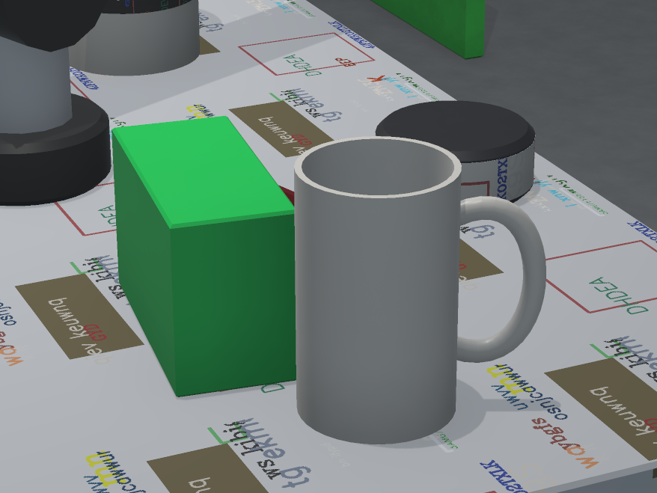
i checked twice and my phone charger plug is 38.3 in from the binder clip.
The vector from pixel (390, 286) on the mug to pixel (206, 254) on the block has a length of 3.5 in.
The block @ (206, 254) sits 34.5 in from the camera.
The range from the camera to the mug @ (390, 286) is 32.8 in.
